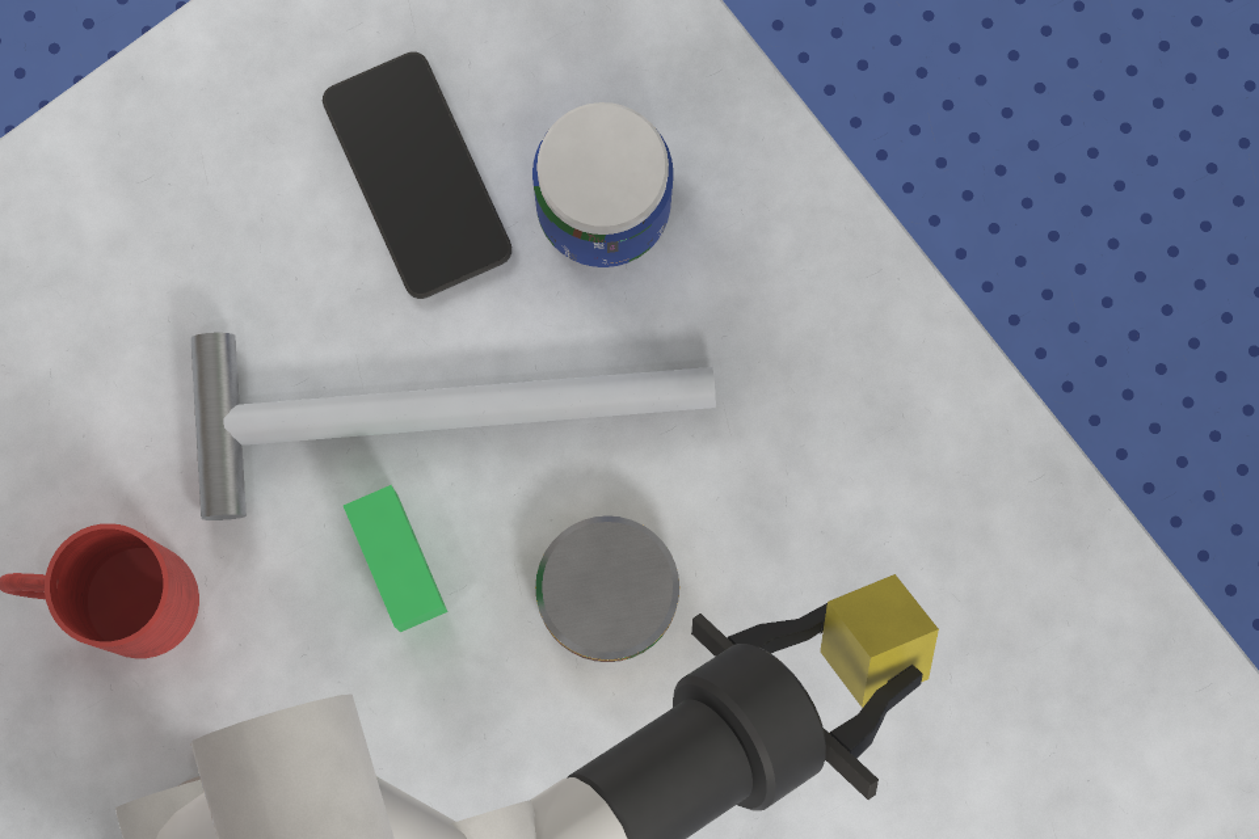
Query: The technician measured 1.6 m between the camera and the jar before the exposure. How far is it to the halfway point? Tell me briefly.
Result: Going by the figure you gave, it's 0.8 m.
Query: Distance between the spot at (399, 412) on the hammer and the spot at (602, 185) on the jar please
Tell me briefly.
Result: It comes to 0.19 m.
